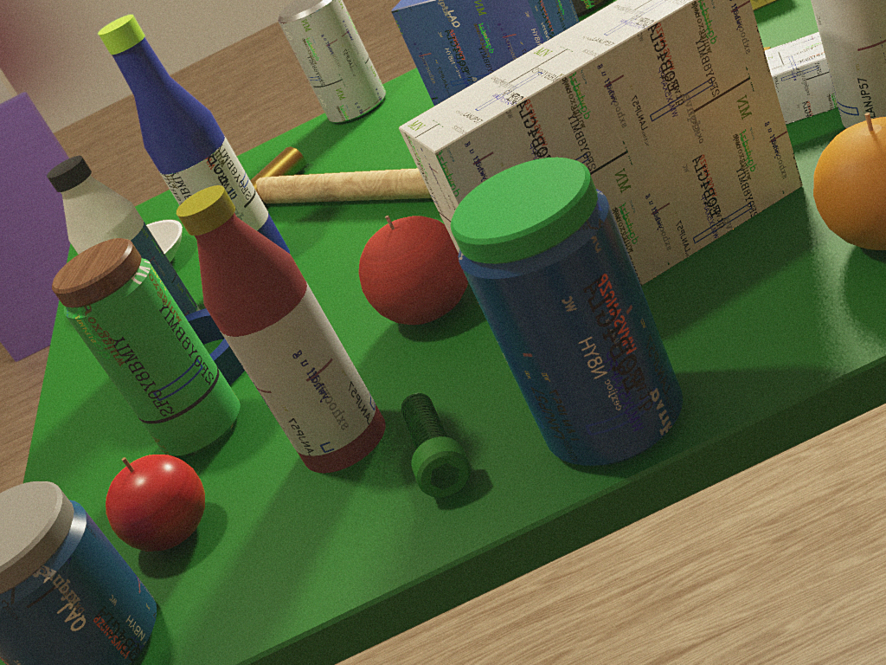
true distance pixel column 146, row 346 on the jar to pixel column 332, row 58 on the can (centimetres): 49.8
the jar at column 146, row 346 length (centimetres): 15.4
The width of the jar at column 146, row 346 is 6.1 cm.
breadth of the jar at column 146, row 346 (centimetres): 6.1
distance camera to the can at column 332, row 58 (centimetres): 115.8
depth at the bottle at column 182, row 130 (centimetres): 91.4
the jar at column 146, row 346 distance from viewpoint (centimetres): 75.5
